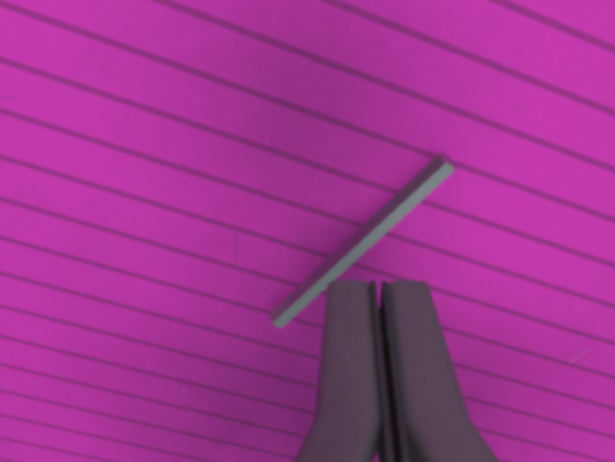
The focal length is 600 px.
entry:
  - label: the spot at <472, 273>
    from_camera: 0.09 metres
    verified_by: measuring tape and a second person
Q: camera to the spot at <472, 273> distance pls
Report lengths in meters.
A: From what you told me, 0.09 metres.
